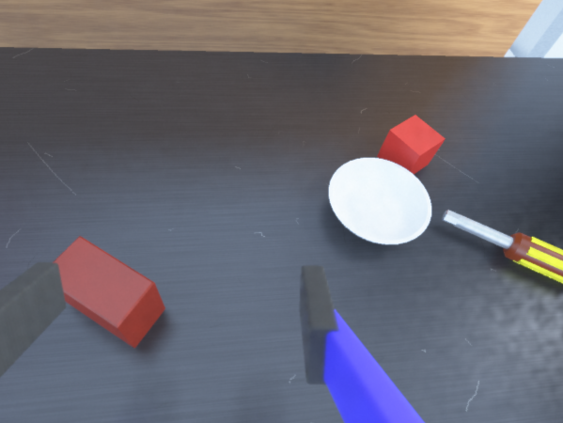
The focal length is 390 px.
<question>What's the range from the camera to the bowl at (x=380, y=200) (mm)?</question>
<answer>Roughly 315 millimeters.</answer>
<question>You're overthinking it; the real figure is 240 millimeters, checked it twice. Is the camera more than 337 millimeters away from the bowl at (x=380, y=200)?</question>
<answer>No.</answer>
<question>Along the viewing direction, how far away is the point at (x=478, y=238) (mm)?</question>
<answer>Roughly 237 millimeters.</answer>
